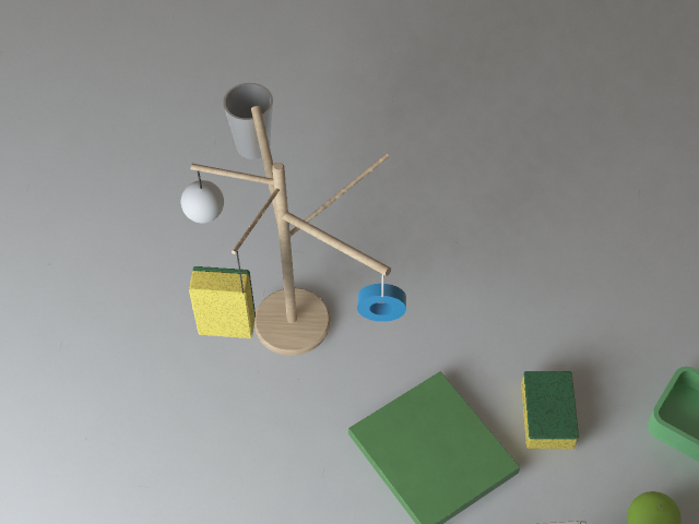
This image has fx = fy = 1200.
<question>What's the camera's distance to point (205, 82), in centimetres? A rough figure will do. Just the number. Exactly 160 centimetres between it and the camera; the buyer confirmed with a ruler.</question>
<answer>160</answer>
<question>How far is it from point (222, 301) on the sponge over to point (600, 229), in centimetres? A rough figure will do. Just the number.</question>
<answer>52</answer>
